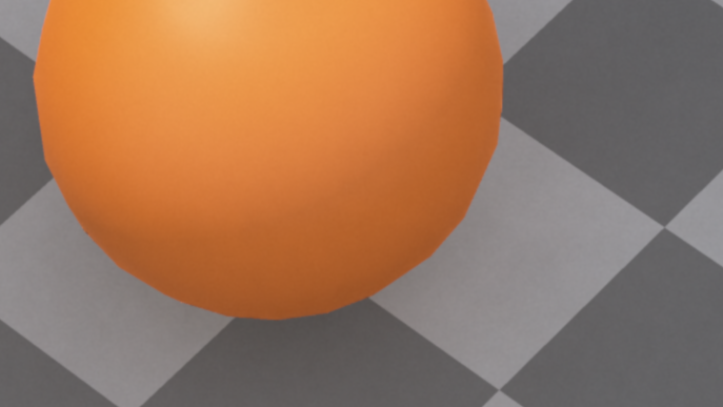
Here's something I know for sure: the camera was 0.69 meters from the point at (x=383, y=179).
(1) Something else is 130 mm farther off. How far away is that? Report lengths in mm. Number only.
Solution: 820
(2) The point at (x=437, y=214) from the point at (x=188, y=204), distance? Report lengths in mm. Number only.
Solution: 39
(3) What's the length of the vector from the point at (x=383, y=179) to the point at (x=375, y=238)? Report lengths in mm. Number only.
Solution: 10
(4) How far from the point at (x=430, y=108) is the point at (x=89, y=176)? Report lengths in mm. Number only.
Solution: 52
